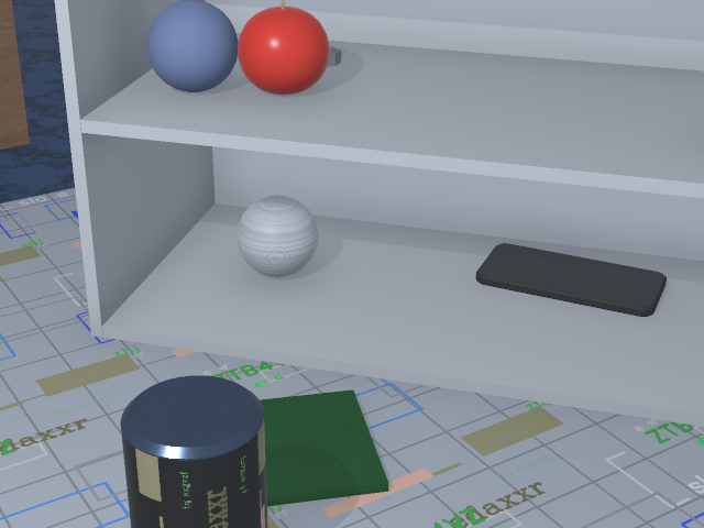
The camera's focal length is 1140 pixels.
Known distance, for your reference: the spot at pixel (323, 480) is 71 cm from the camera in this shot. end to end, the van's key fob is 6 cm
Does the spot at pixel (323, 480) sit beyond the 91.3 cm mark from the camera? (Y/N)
N

